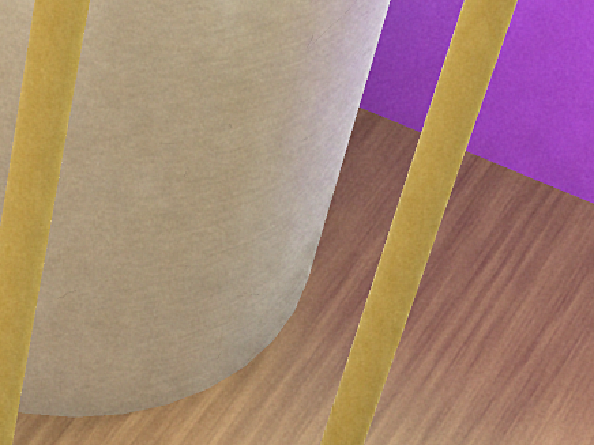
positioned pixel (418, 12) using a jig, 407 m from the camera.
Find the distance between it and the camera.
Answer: I think there's been a mix-up: it looks like 407 millimetres, not 407 m.
